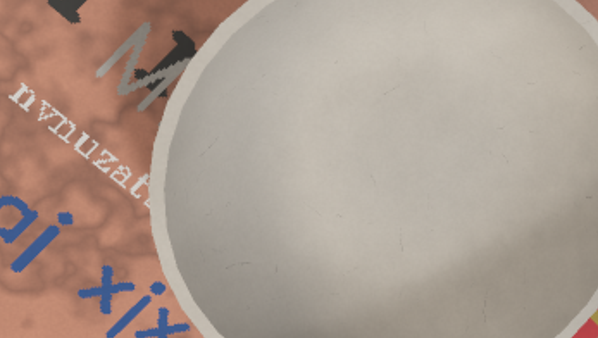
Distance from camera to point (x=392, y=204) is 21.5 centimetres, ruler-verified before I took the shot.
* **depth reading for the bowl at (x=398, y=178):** 21.3 centimetres.
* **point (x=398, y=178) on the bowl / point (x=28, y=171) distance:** 8.6 centimetres.
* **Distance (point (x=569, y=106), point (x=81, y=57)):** 11.1 centimetres.
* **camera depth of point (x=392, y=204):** 21.5 centimetres.
